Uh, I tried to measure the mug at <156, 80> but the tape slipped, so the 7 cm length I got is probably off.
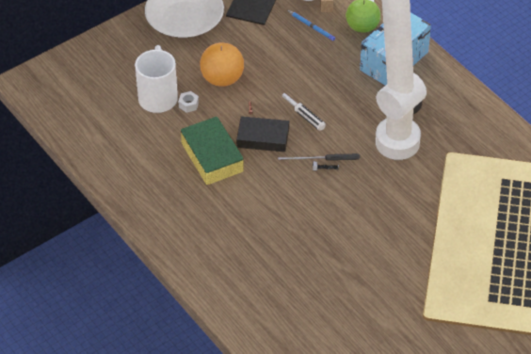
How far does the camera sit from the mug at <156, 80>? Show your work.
Real size ≈ 11.0 cm
Edge pixels: (154, 50), (158, 112)
Apparent size = √((158 - 154)² + (112 - 50)²) = 62 px
Focal length ≈ 1680 px
Depth = focal length × real size / apparent size = 1680 × 11.0 / 62 = 298.1 cm
